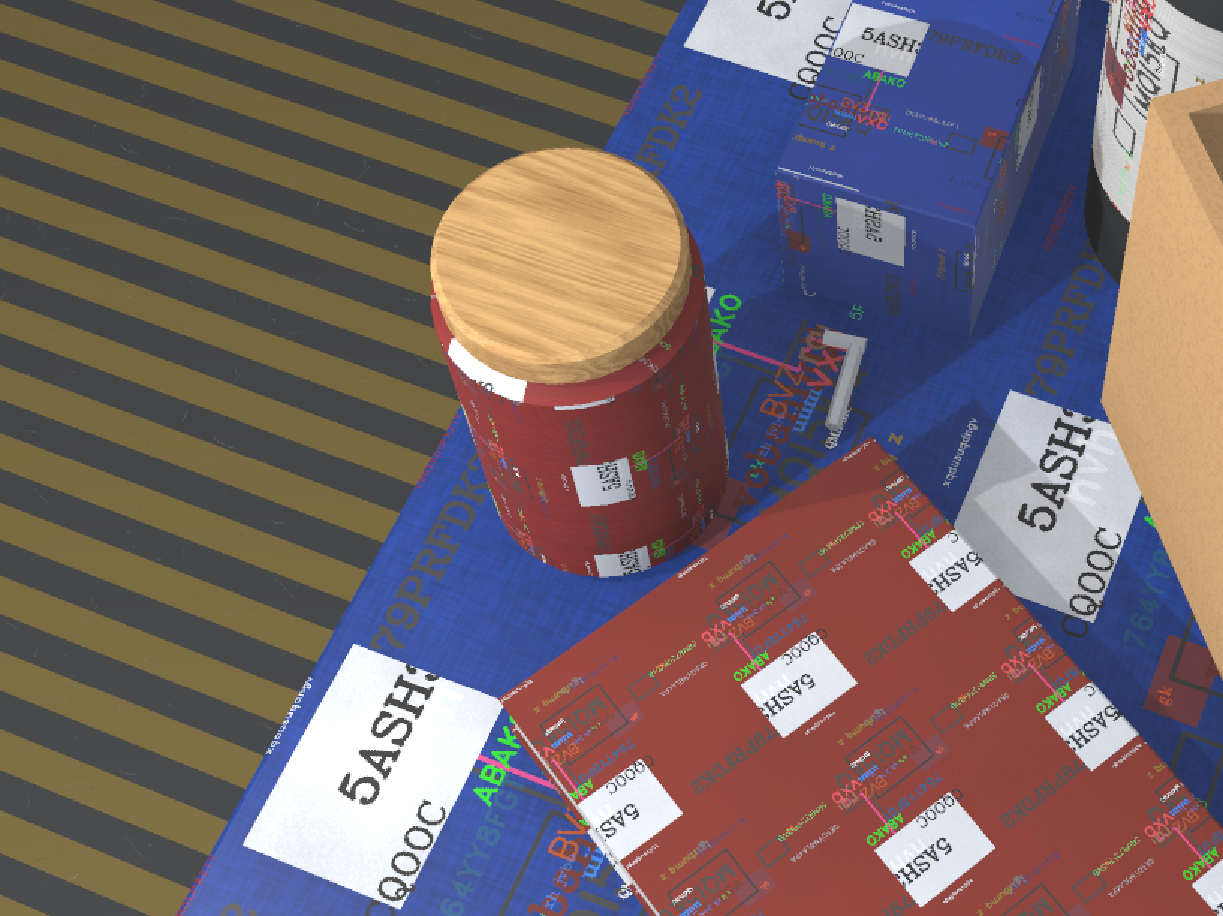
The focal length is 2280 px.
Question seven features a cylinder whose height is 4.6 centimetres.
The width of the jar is 7 centimetres.
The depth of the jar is 61 centimetres.
